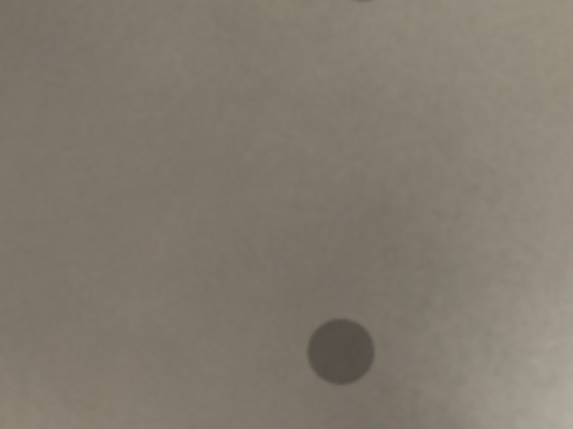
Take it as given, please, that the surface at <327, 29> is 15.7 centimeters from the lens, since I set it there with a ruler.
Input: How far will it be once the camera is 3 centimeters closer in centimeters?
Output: That would be 12.7 centimeters.
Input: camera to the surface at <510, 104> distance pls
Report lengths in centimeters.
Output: The camera is 15.7 centimeters from the surface at <510, 104>.
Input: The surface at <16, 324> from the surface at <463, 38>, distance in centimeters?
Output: Straight line: 6.5 centimeters.
